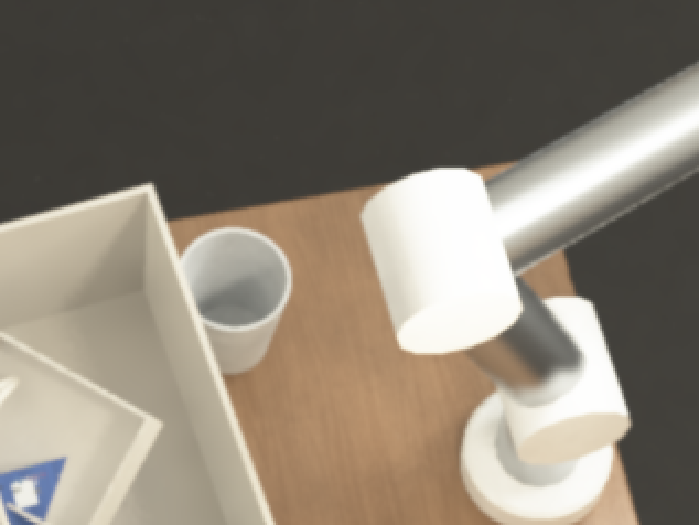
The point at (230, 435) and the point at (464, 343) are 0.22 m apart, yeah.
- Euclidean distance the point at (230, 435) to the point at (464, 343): 0.22 m
